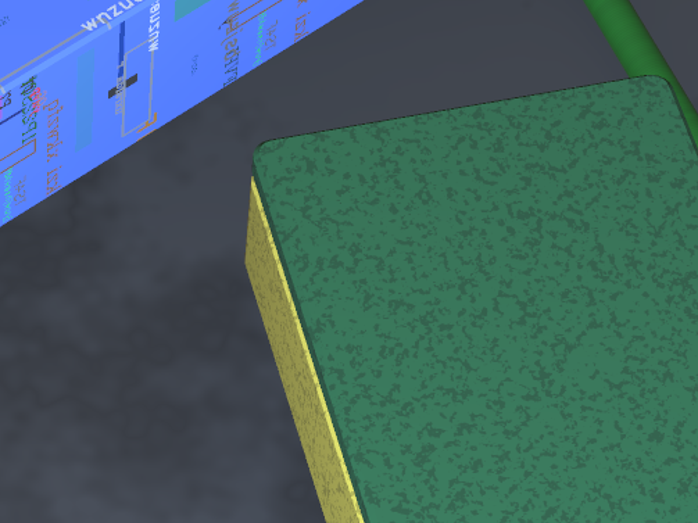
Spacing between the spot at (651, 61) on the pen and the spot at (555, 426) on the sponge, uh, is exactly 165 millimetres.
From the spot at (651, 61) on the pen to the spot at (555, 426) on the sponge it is 165 millimetres.
